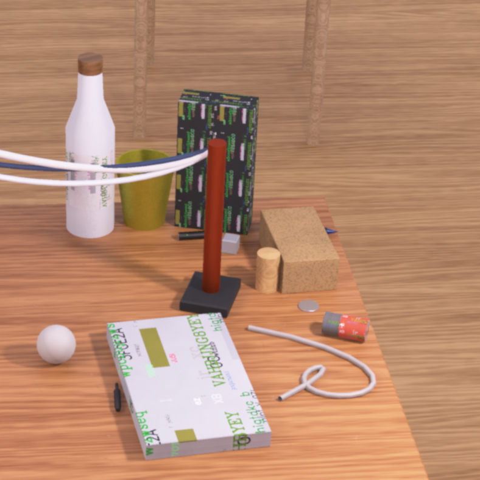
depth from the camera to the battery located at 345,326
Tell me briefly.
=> Maybe 188 centimetres.
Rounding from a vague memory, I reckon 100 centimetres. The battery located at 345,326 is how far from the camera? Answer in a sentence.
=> That's 188 centimetres.
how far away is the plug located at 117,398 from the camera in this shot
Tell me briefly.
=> Around 177 centimetres.
